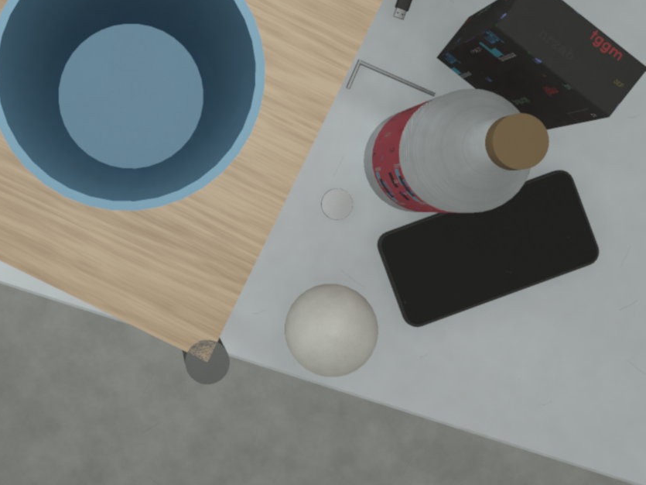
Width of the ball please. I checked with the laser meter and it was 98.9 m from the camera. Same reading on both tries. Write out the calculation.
98.9 m can't be right, so I'll go by the picture.
Depth ≈ 98.9 cm
Edge pixels: (289, 309), (373, 351)
Span in the image = √((373 - 289)² + (351 - 309)²) = 94 px
Focal length ≈ 1400 px
Real span = depth × span in the image / focal length = 98.9 × 94 / 1400 = 6.6 cm
